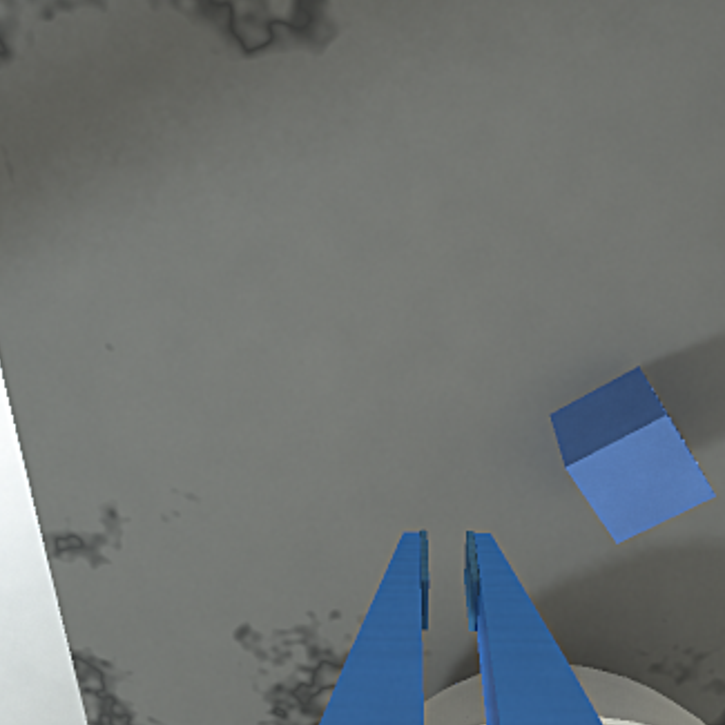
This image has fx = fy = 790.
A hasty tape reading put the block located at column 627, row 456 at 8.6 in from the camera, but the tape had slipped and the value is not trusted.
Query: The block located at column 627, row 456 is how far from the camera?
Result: About 10.2 in
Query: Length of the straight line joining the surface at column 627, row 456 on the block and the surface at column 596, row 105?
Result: About 4.5 in
